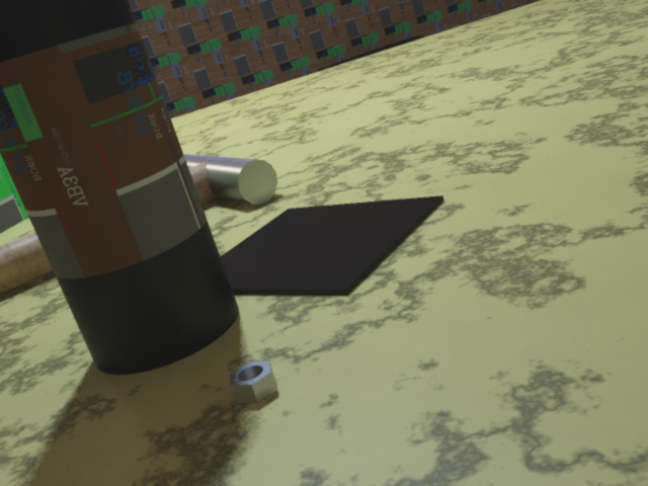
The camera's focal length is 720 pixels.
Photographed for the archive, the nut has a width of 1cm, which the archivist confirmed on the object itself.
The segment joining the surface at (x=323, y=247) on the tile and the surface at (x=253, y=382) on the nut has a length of 8.7cm.
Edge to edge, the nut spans 1cm.
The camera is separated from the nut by 16.5cm.
